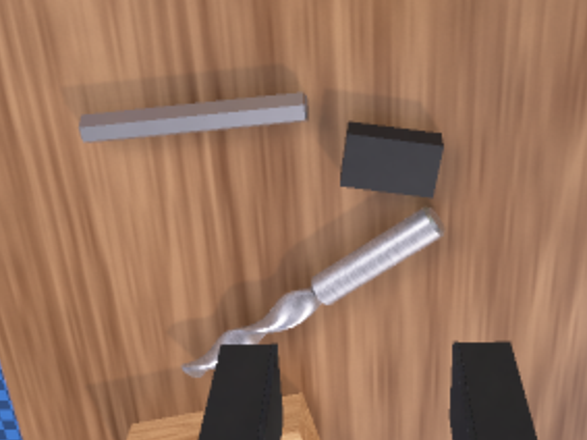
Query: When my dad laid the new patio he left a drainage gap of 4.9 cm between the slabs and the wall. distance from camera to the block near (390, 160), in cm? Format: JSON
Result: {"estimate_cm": 23.1}
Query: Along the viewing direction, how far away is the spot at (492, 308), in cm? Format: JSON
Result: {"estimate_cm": 26.9}
